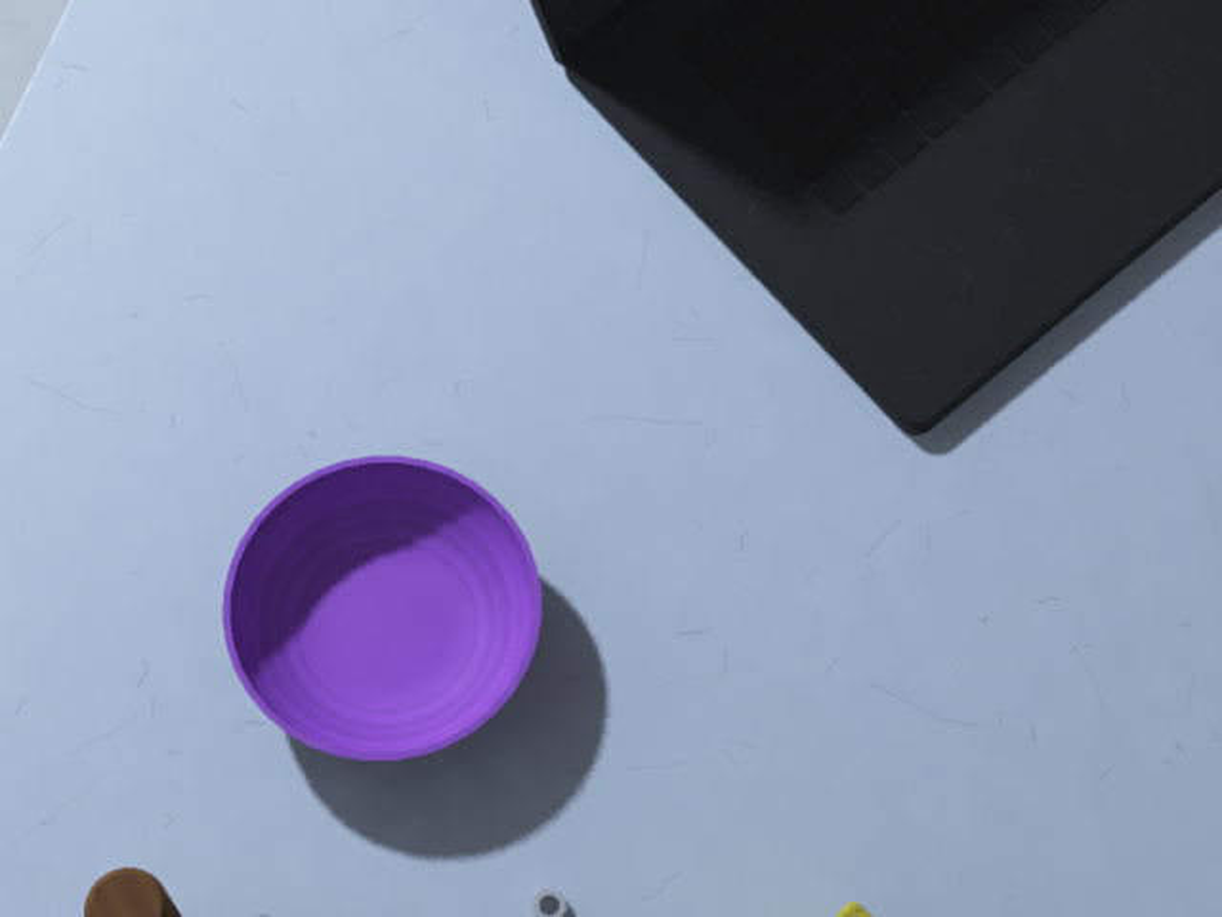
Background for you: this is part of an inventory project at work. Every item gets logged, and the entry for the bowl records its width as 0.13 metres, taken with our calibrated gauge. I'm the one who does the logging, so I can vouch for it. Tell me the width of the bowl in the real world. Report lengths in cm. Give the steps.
True size ≈ 13.0 cm, as given
No estimate is needed, so the answer is 13.0 cm.
